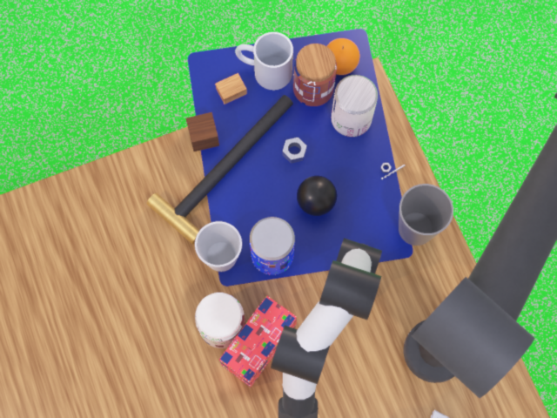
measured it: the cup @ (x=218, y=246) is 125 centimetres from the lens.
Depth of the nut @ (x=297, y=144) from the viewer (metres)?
Approx. 1.29 m
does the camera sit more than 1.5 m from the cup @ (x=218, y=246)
No
